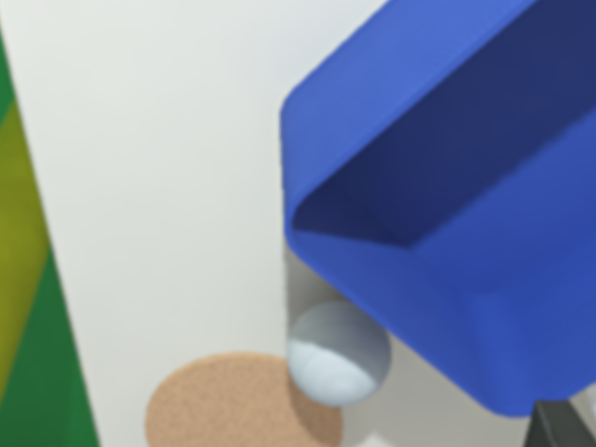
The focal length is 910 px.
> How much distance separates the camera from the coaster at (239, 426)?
41.6cm
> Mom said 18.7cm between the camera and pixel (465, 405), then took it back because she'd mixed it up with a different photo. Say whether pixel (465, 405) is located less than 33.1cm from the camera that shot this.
no
